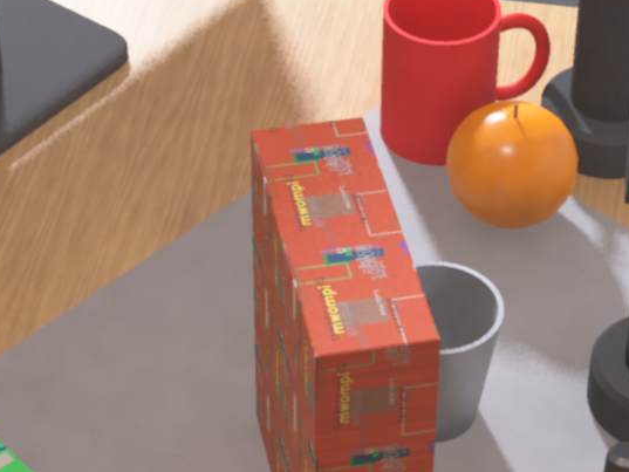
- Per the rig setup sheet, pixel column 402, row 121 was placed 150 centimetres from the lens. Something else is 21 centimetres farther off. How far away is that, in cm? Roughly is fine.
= 171
